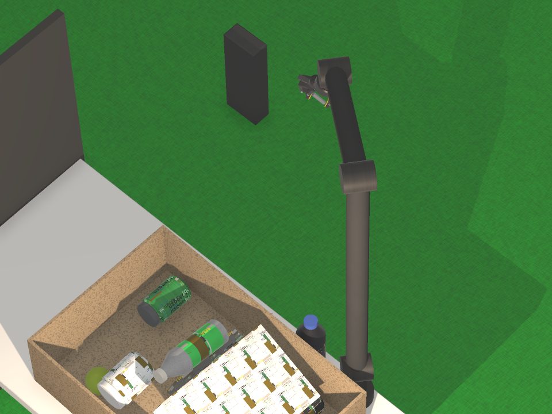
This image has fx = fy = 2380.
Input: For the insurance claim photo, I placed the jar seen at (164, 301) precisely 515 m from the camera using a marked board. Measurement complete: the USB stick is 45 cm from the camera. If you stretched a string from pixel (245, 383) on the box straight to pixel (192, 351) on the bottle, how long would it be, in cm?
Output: roughly 14 cm
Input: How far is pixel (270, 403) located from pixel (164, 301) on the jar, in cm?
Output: roughly 39 cm
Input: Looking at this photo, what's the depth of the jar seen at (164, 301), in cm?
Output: I think there's been a mix-up: it looks like 515 cm, not 515 m.
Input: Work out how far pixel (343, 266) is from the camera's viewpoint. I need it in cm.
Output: roughly 601 cm
